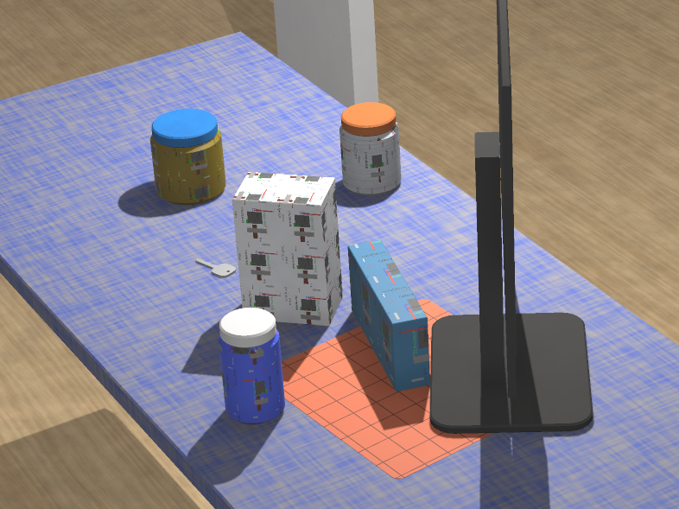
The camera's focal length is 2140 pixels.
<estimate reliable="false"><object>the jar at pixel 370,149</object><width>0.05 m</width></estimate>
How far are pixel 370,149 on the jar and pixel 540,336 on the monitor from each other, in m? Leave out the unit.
0.4
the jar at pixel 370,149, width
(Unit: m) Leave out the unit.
0.07
